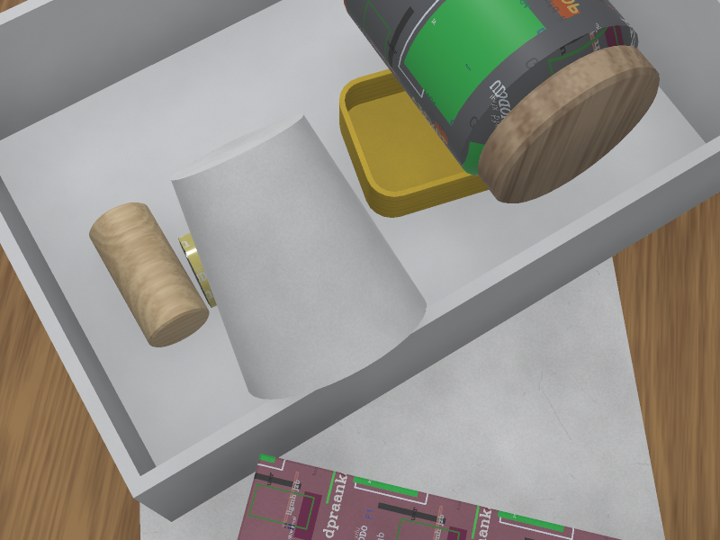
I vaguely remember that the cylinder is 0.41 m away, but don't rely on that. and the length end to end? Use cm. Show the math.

Distance from the camera ≈ 41.0 cm
Edges: (110, 210), (185, 337)
Span in the image = √((185 - 110)² + (337 - 210)²) = 147 px
Focal length ≈ 970 px
Real span = distance from the camera × span in the image / focal length = 41.0 × 147 / 970 = 6.2 cm
